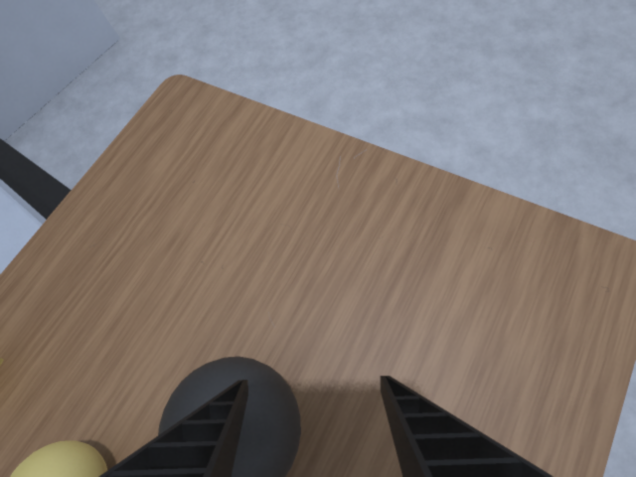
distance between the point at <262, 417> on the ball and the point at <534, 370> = 12.9 centimeters.
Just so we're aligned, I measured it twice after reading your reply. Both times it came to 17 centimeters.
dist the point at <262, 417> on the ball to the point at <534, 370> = 17 centimeters.
